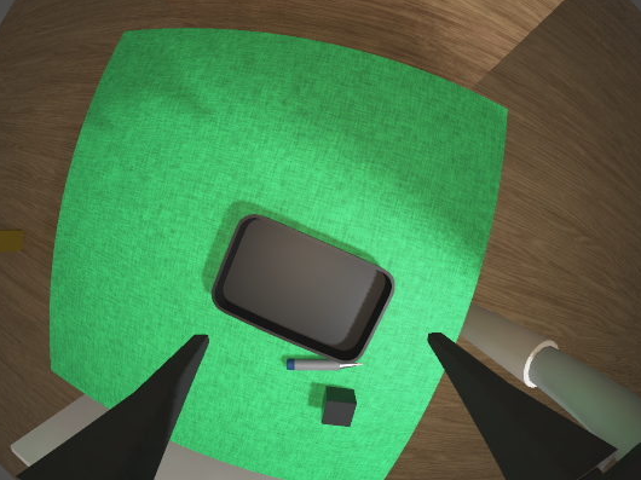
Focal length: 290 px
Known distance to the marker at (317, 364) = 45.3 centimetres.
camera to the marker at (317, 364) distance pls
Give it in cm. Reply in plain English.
The distance between the lens and the marker at (317, 364) is 45.3 centimetres.
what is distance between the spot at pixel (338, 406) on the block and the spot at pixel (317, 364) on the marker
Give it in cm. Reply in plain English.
Straight-line distance, the spot at pixel (338, 406) on the block to the spot at pixel (317, 364) on the marker: 8.1 centimetres.
